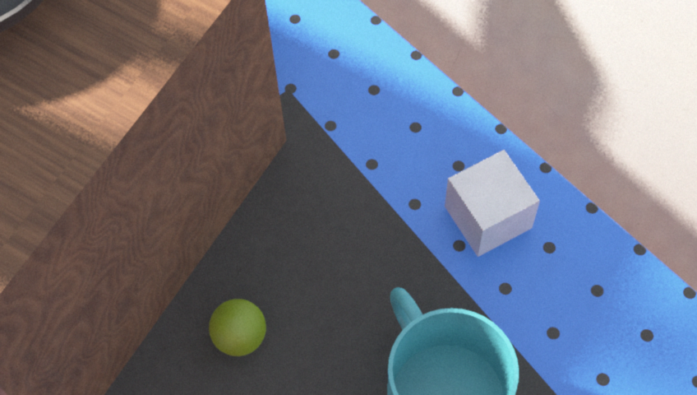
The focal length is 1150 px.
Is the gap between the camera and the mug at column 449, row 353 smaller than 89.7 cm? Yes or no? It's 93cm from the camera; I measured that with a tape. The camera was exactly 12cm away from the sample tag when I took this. no
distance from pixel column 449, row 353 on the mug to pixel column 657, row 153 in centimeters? about 42.6 cm
